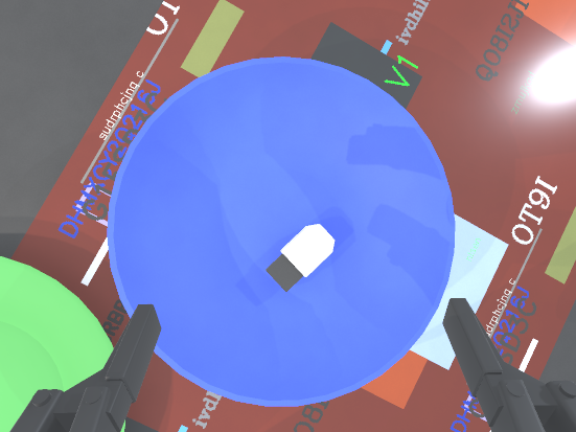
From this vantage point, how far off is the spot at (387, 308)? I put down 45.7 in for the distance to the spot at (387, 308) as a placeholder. 8.4 in.
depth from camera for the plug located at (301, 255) 8.5 in.
